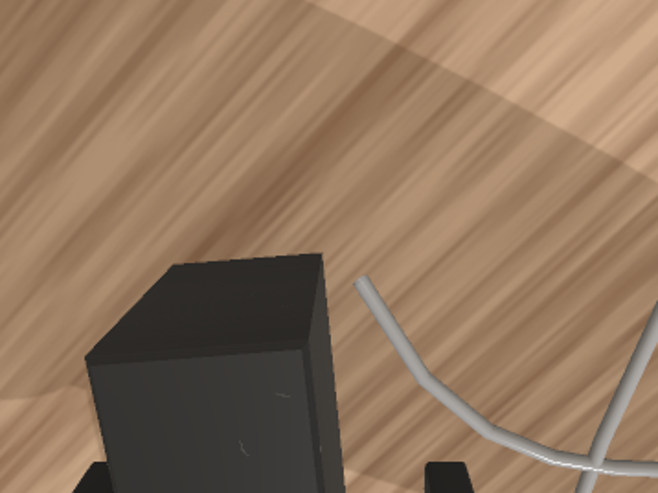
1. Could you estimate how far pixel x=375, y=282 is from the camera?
7.2 in
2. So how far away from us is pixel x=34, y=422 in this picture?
7.7 in
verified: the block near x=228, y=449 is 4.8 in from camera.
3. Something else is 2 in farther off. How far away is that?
6.8 in
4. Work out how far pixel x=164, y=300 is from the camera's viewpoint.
5.8 in
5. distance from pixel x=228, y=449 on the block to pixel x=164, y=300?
1.6 in
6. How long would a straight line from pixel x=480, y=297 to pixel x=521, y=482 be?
2.5 in
